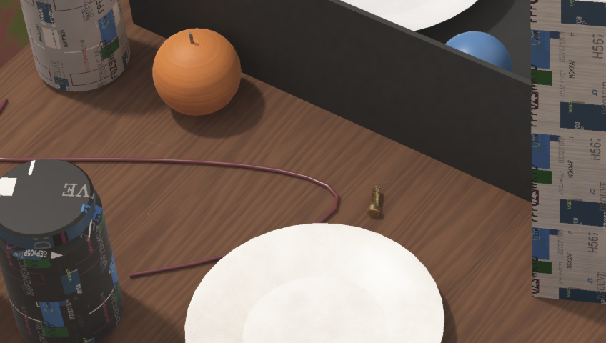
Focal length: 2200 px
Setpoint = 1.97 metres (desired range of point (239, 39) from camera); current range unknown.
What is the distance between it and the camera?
1.66 metres

